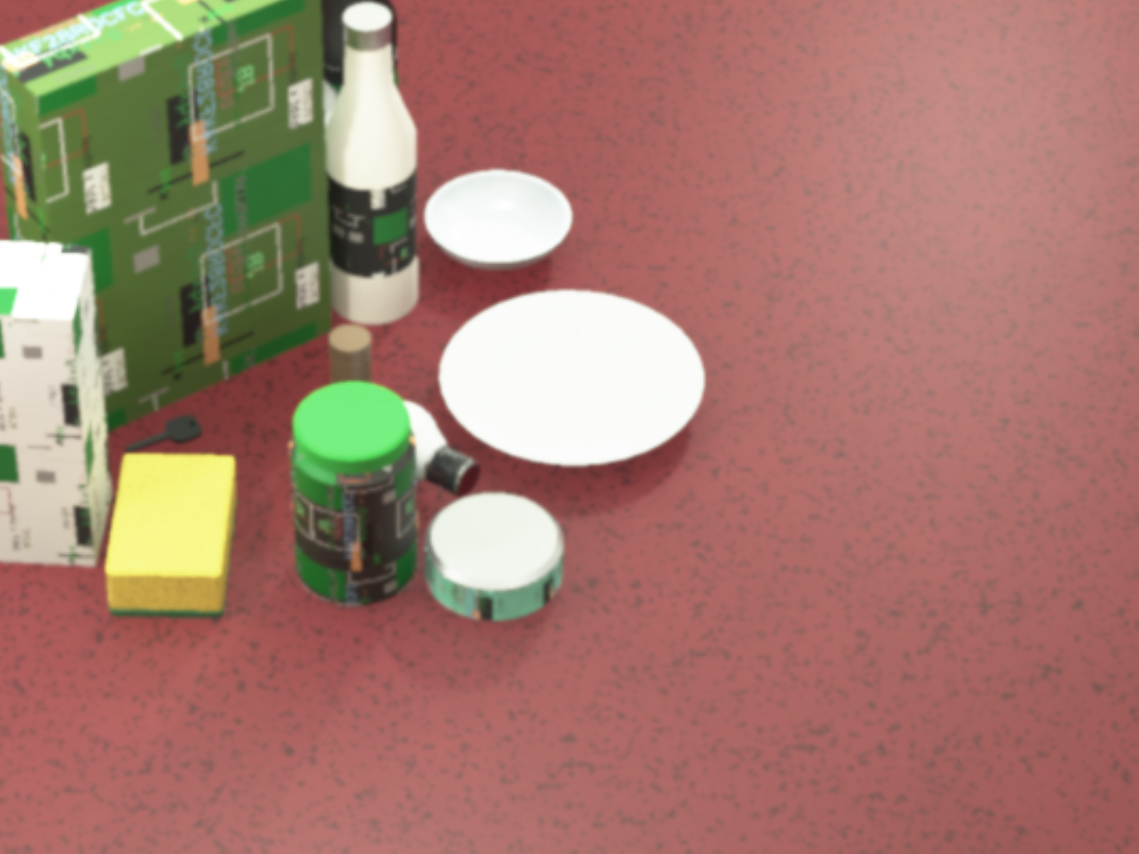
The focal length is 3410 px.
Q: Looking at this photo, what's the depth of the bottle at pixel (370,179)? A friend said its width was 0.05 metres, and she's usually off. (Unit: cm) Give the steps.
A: True size: about 5.7 cm
Edges: (328, 163), (415, 163)
Size in the image = 415 - 328 = 87 px
Depth = focal length * true size / size in the image = 3410 * 5.7 / 87 = 223.4 cm
